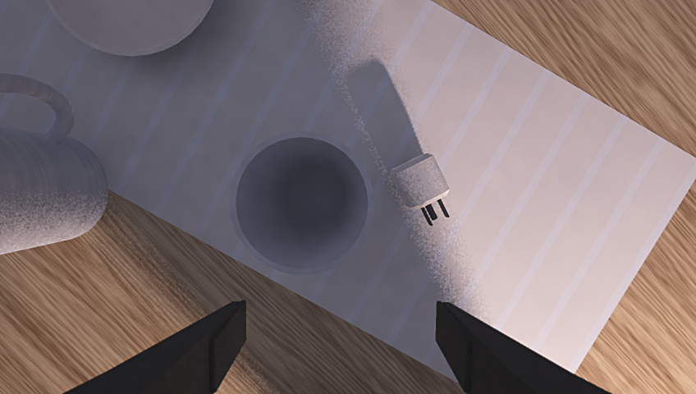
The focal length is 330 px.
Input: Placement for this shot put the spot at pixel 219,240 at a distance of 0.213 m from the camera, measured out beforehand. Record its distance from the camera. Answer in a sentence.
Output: The range from the camera to the spot at pixel 219,240 is 0.213 m.
